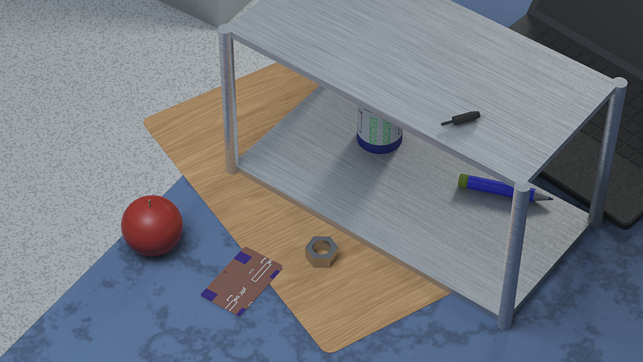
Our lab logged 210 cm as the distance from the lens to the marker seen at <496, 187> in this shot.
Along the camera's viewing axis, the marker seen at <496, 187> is 210 cm out.
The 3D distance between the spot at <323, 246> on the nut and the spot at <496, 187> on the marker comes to 23 cm.
